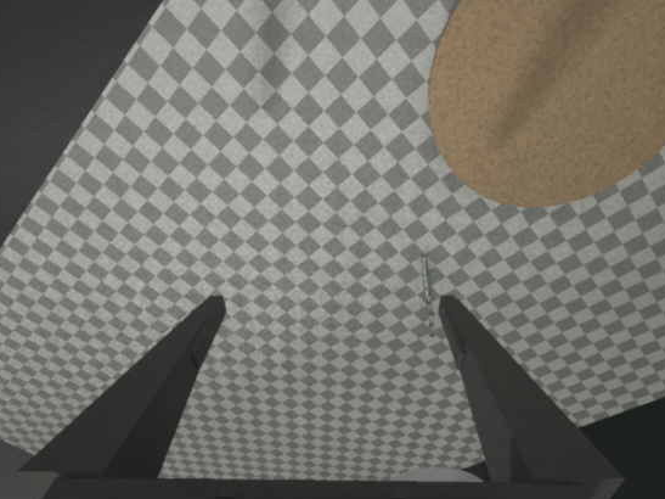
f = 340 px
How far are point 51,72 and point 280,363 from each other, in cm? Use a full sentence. The direct distance between point 51,72 and point 280,363 works out to 18.5 cm.
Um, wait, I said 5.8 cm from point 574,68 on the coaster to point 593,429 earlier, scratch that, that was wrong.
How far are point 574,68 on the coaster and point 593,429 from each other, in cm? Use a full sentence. The distance from point 574,68 on the coaster to point 593,429 is 24 cm.
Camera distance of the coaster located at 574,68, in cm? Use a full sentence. The coaster located at 574,68 is at a depth of 12.2 cm.
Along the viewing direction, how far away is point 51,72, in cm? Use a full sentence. In camera coordinates, point 51,72 has a depth of 14.3 cm.
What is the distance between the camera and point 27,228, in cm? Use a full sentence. Measured from the camera, point 27,228 is 18.4 cm away.
